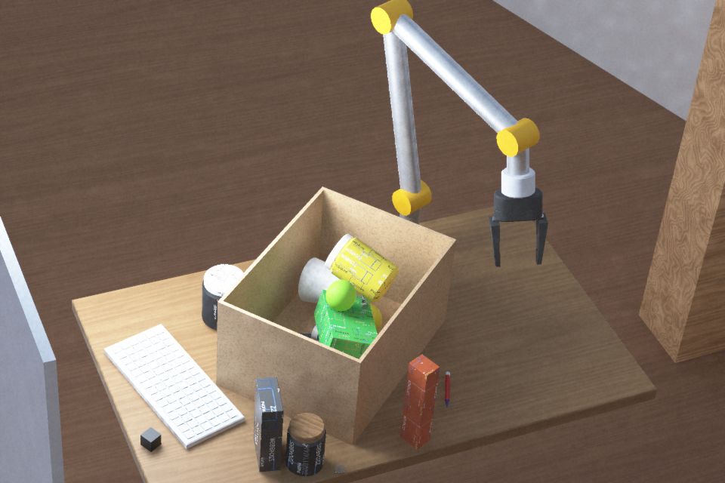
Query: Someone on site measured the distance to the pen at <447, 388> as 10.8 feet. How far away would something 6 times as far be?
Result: 64.8 feet
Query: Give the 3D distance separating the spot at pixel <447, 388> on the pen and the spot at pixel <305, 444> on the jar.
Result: 1.2 feet
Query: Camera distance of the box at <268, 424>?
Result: 9.9 feet
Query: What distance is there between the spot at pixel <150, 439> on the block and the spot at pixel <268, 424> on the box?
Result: 0.8 feet
